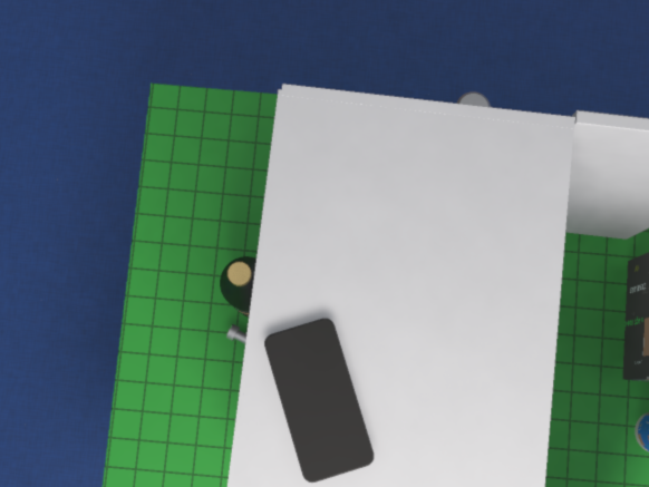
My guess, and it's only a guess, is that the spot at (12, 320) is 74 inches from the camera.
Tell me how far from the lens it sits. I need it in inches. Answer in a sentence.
The spot at (12, 320) sits 89.7 inches from the camera.
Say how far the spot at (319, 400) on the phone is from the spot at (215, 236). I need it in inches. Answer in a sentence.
The 3D distance between the spot at (319, 400) on the phone and the spot at (215, 236) comes to 27.4 inches.
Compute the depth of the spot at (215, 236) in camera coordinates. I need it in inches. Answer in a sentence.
Along the camera's viewing axis, the spot at (215, 236) is 63.7 inches out.
